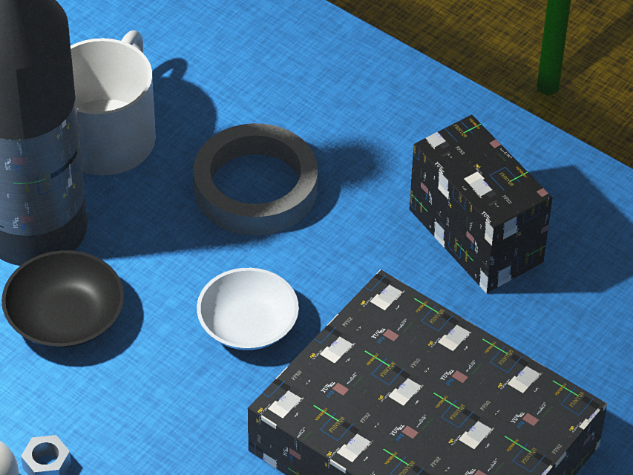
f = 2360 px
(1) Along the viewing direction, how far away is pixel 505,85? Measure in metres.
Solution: 2.95 m.
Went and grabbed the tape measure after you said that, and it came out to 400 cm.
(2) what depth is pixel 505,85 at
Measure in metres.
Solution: 4 m.
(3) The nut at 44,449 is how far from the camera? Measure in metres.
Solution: 2.45 m.
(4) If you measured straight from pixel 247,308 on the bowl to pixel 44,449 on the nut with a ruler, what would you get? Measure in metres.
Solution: 0.28 m.
